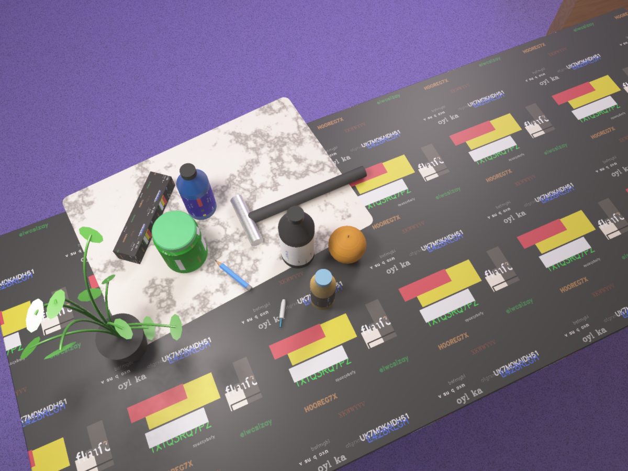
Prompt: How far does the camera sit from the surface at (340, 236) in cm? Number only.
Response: 104.8

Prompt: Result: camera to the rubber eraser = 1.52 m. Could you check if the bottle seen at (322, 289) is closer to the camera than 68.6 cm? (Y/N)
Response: N

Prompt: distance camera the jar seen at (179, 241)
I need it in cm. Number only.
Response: 99

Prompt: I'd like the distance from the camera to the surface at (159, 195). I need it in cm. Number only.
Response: 111.7

